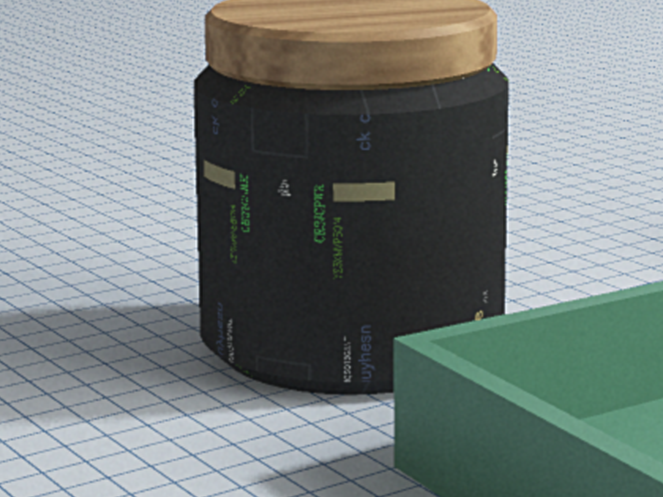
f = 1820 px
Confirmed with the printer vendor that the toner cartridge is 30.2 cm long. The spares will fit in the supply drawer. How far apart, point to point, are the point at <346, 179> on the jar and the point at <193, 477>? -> Looks like 8.5 cm.
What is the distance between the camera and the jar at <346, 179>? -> Roughly 46.4 cm.
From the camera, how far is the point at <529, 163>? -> That's 72.4 cm.
